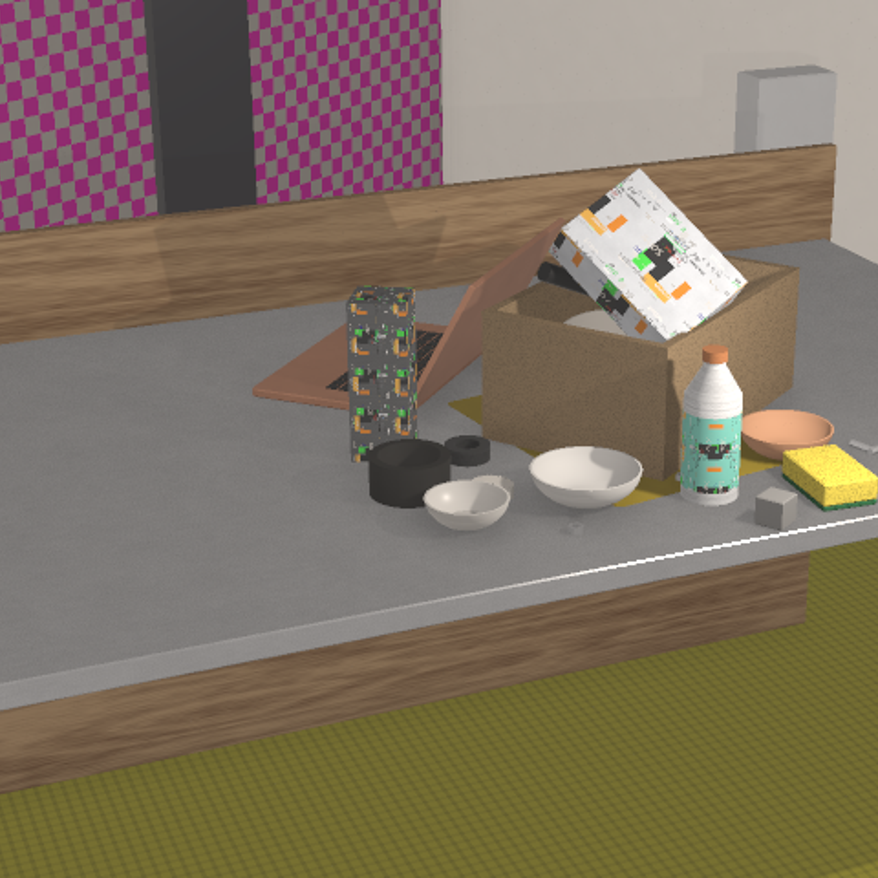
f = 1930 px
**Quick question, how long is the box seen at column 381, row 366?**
0.19m

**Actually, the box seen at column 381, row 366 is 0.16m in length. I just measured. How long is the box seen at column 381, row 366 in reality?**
0.16m

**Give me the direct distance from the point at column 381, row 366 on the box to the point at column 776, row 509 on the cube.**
0.43m

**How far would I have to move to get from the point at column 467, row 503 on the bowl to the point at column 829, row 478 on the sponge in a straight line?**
0.36m

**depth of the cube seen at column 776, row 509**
1.86m

